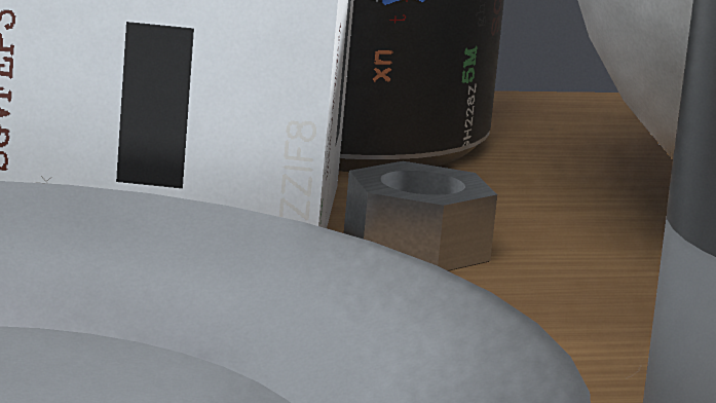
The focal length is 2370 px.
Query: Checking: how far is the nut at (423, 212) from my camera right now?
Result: I'd say 445mm.
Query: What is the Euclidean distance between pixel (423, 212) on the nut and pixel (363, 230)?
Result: ~13mm
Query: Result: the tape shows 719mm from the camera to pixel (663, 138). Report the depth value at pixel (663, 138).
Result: Depth: 719mm.
